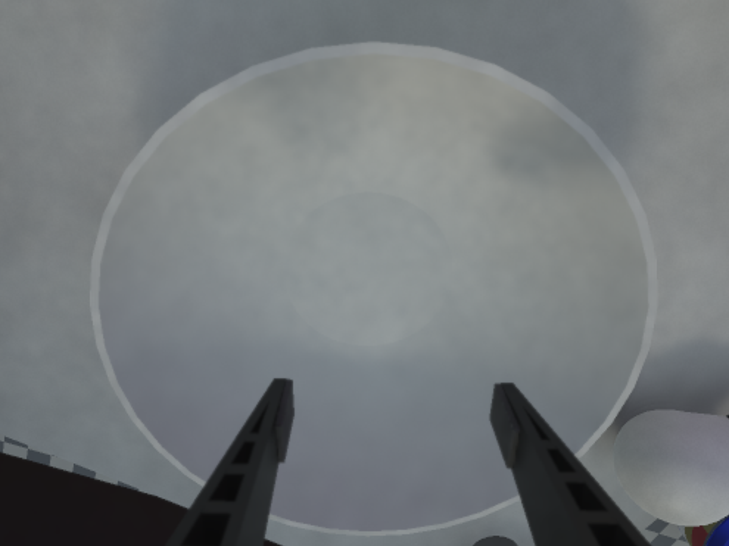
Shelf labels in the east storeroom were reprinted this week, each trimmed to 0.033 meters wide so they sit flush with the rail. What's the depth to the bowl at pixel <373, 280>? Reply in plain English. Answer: The bowl at pixel <373, 280> is at a depth of 0.231 meters.
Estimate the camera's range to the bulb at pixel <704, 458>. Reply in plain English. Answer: Relative to the camera, the bulb at pixel <704, 458> sits at a depth of 0.226 meters.
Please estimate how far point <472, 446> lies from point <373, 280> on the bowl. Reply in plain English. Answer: A string stretched from point <373, 280> on the bowl to point <472, 446> would measure 0.091 meters.
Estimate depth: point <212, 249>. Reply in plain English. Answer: Relative to the camera, point <212, 249> sits at a depth of 0.208 meters.
